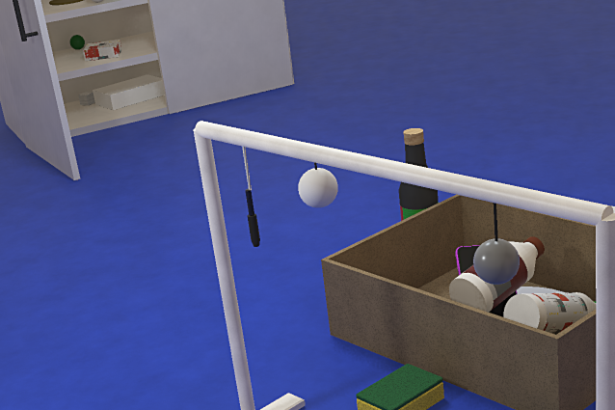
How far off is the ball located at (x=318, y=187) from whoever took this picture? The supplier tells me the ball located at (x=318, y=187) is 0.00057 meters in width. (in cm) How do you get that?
0.00057 meters can't be right, so I'll go by the picture.
True size ≈ 3.8 cm
Edge pixels: (300, 196), (334, 179)
Apparent size = √((334 - 300)² + (196 - 179)²) = 38 px
Focal length ≈ 1070 px
Depth = focal length · true size / apparent size = 1070 · 3.8 / 38 = 107.0 cm
